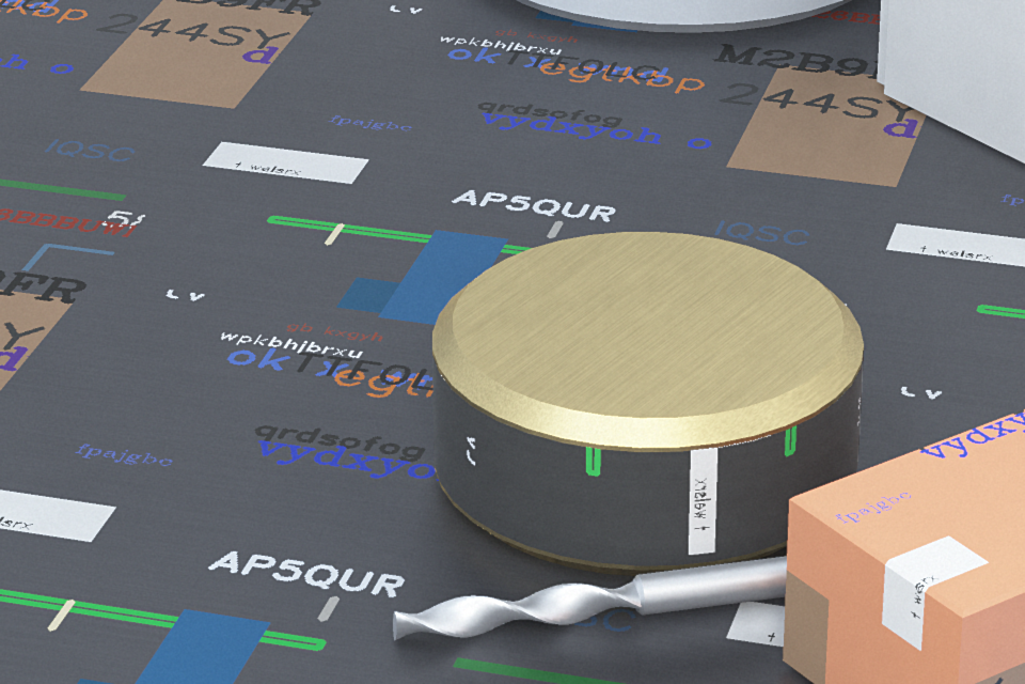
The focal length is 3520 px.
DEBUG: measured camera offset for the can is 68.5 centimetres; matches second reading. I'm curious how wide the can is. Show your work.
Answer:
Depth ≈ 68.5 cm (given)
Endpoints: (434, 403), (861, 403)
Size in pixels = 861 − 434 = 427 px
True size = depth × size in pixels ÷ focal length = 68.5 × 427 ÷ 3520 = 8.3 cm
